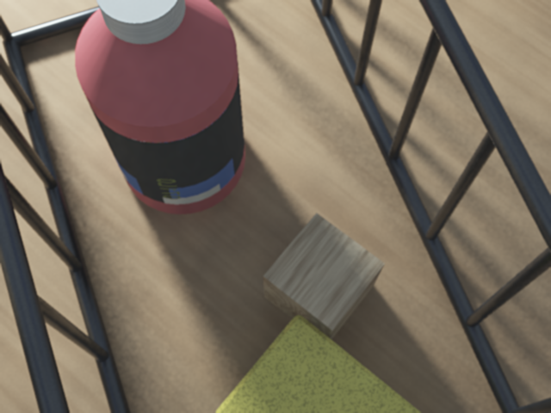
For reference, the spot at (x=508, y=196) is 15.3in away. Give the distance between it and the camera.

15.3in

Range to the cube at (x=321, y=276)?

13.2in

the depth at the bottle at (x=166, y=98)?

11.2in

